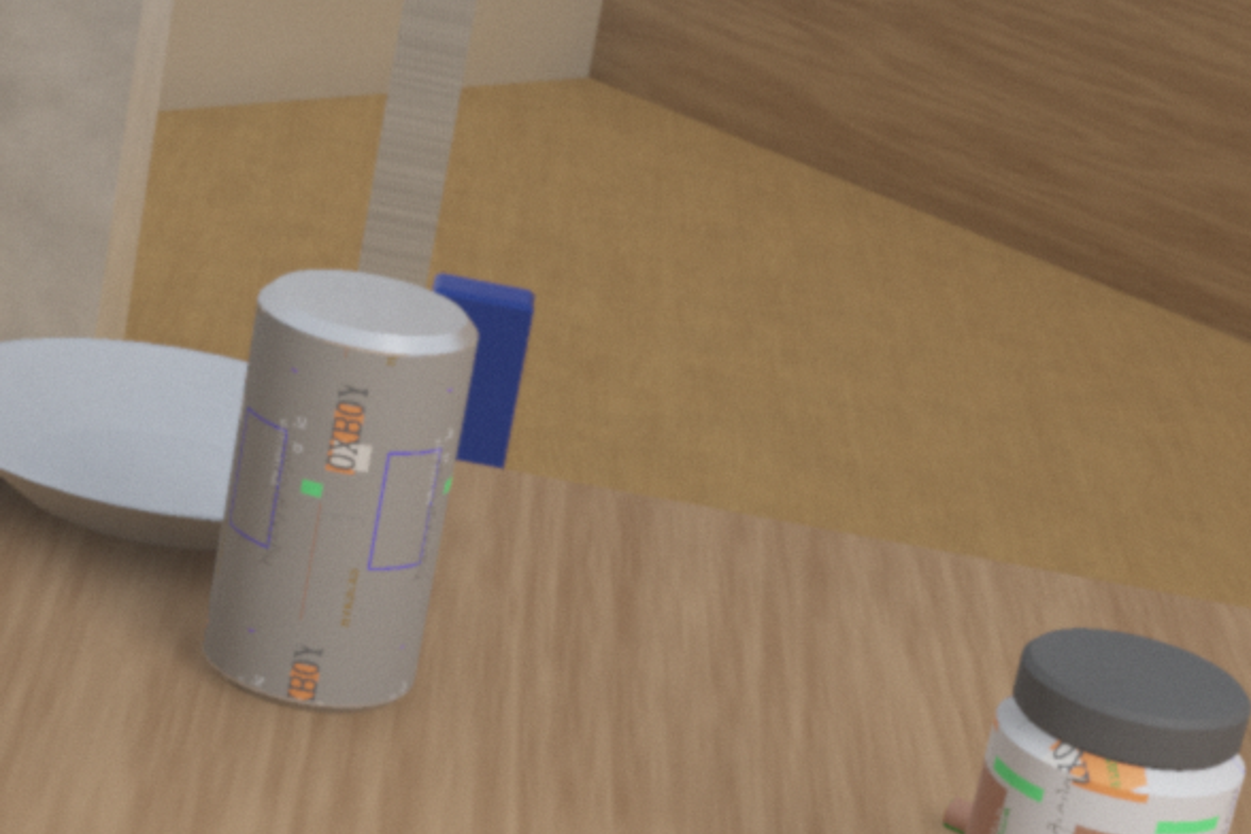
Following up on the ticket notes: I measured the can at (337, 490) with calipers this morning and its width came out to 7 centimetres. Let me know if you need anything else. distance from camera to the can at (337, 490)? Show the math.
Real size ≈ 7.0 cm (from the question)
Edge pixels: (230, 474), (445, 510)
Size in pixels = sqrt((445 - 230)^2 + (510 - 474)^2) = 218 px
Focal length ≈ 3810 px
Distance = focal length * real size / size in pixels = 3810 * 7.0 / 218 = 122.3 cm
